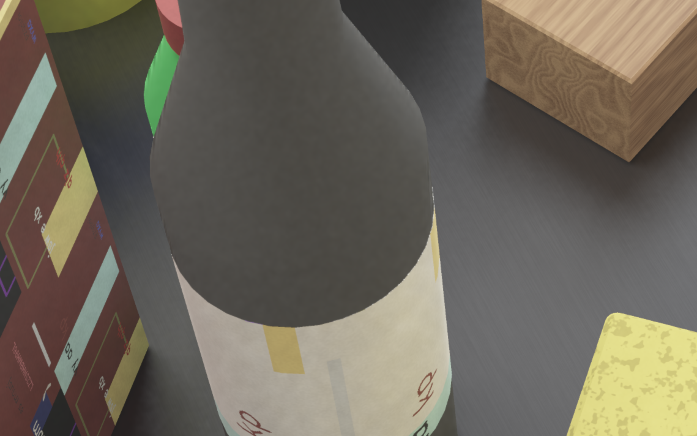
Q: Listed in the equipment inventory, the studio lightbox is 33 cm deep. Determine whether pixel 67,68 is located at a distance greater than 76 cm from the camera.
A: nope
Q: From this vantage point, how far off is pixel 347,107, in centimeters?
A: 42
